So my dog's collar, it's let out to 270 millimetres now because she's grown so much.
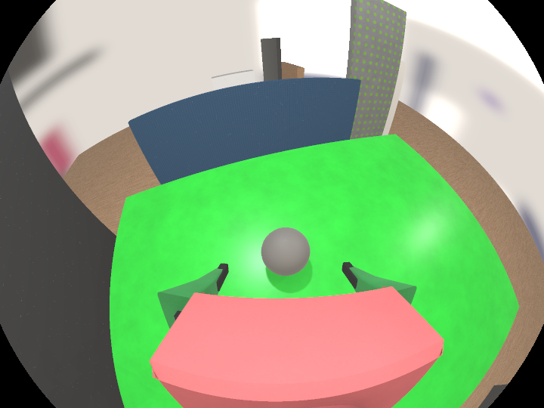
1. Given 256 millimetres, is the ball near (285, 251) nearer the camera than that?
yes
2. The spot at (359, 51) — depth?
The depth is 755 millimetres.
